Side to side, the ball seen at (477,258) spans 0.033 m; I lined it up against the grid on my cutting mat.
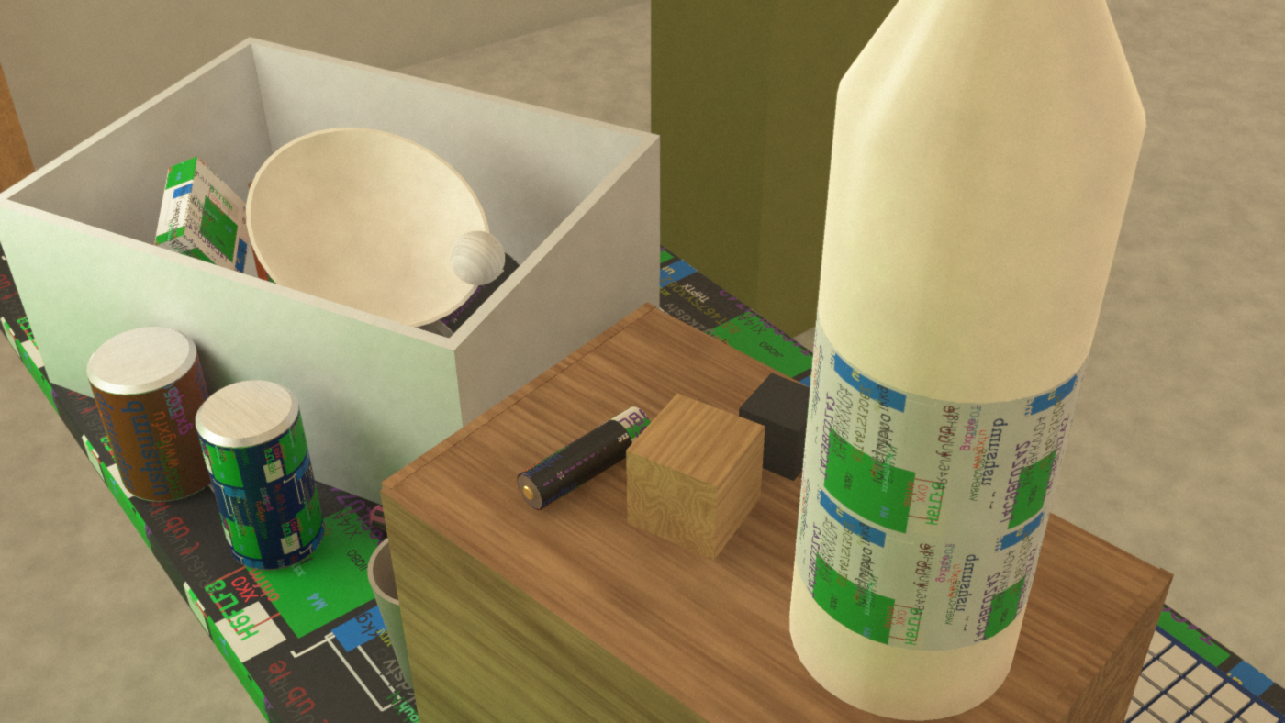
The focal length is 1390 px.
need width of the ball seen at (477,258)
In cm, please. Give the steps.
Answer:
Real span ≈ 3.3 cm, as given
No estimate is needed, so the answer is 3.3 cm.
